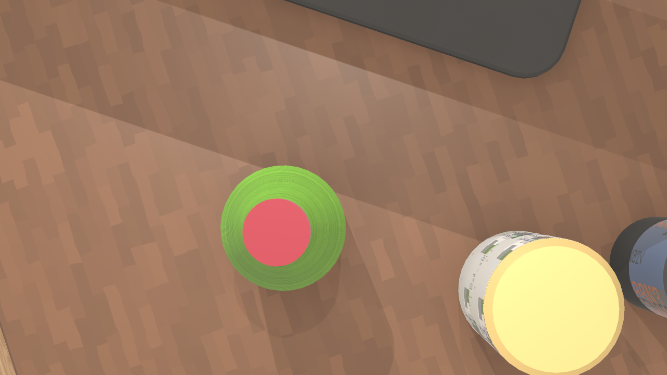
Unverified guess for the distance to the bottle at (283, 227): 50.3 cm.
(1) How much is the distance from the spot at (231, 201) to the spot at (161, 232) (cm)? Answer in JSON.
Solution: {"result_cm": 14.9}
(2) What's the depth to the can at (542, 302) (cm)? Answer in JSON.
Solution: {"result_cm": 49.5}
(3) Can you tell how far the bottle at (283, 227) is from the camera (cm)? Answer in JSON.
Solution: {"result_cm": 42}
